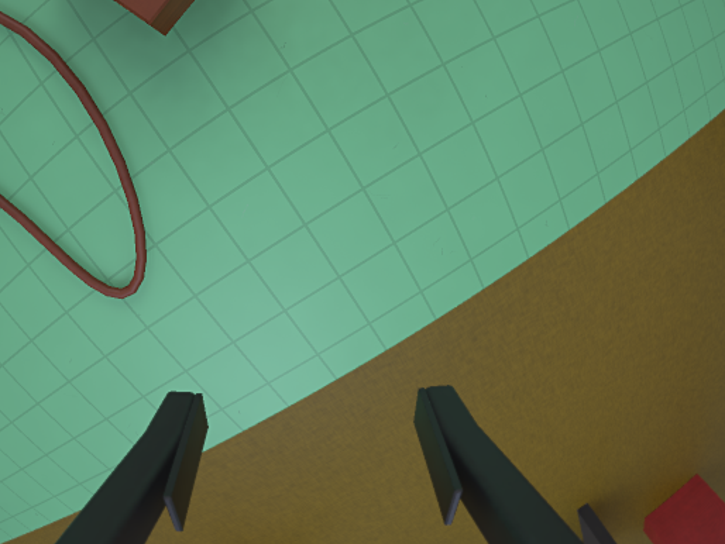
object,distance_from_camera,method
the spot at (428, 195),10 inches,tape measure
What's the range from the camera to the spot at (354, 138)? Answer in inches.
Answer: 9.1 inches
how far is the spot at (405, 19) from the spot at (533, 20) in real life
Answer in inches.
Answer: 3.3 inches
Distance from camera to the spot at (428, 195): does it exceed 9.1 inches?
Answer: yep
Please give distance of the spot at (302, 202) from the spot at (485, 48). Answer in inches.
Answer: 5.5 inches
